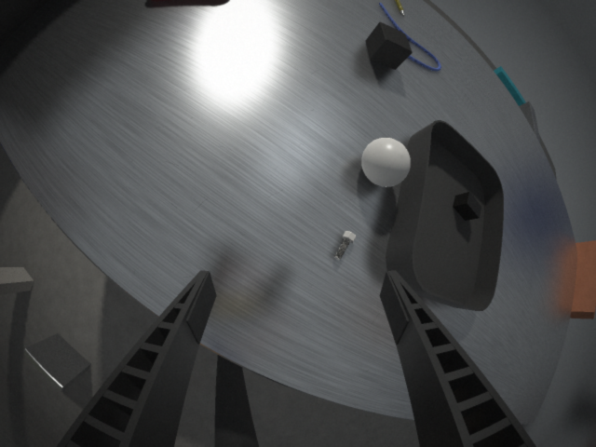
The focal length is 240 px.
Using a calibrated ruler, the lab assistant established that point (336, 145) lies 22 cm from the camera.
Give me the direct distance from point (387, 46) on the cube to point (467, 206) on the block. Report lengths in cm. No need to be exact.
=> 22 cm
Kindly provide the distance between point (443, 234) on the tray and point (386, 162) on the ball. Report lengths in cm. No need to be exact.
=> 13 cm
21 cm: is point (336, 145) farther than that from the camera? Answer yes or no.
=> yes
